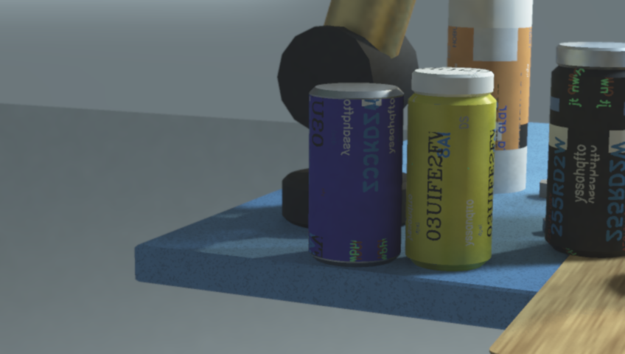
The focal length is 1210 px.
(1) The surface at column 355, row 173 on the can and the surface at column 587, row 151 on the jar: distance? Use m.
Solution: 0.165
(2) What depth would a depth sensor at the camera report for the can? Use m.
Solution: 0.82
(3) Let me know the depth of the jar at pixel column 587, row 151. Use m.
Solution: 0.843
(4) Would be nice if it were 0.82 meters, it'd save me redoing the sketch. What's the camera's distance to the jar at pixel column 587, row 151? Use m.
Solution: 0.843
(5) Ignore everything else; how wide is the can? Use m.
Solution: 0.064
